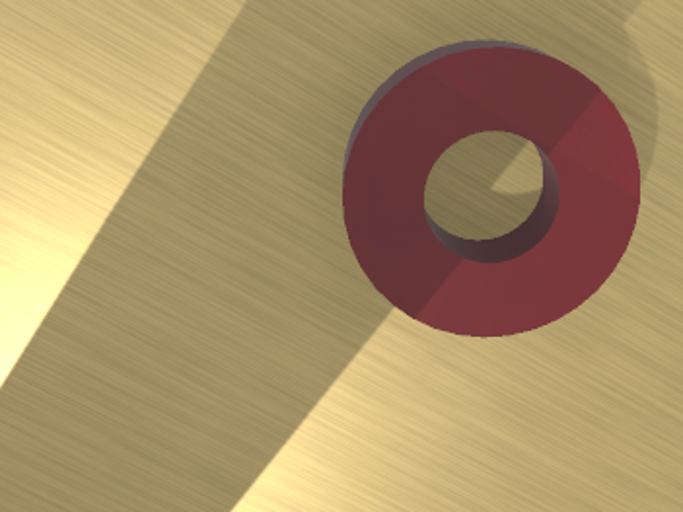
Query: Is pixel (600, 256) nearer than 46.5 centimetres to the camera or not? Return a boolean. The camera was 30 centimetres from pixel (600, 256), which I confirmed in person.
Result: true
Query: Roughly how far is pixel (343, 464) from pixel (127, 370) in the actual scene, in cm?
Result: 8.5 centimetres
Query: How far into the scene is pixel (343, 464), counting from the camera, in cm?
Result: 35.1 centimetres
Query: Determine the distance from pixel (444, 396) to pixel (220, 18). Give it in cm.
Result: 15.2 centimetres
